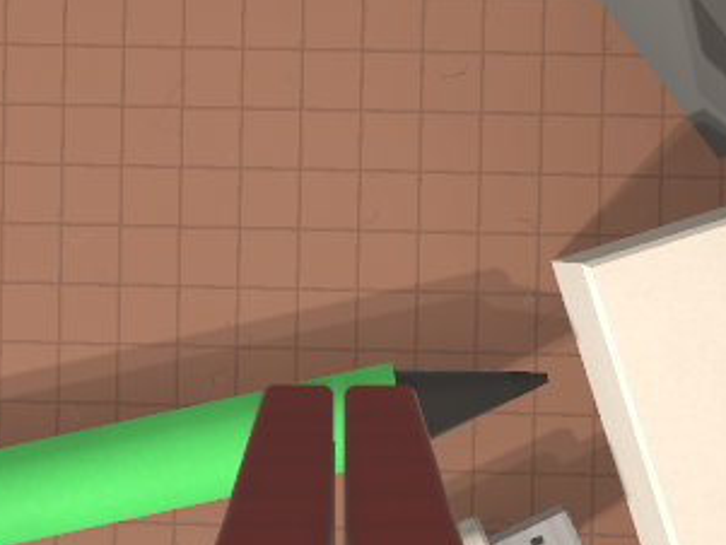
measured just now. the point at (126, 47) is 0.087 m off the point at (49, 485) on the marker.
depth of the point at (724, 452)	0.188 m
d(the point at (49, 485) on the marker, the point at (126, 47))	0.087 m
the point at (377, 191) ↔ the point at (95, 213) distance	0.057 m
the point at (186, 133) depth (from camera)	0.222 m
